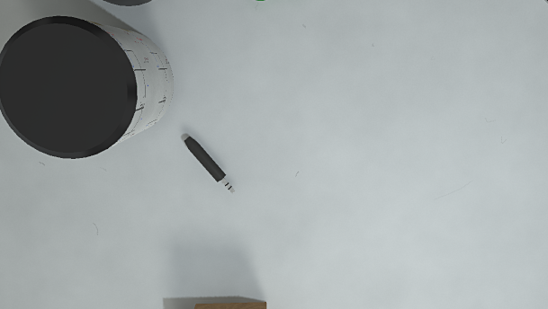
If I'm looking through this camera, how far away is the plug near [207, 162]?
approximately 37.2 cm
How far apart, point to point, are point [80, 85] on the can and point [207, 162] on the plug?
approximately 12.8 cm
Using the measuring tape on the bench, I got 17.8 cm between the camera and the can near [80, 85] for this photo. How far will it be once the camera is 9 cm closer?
8.8 cm
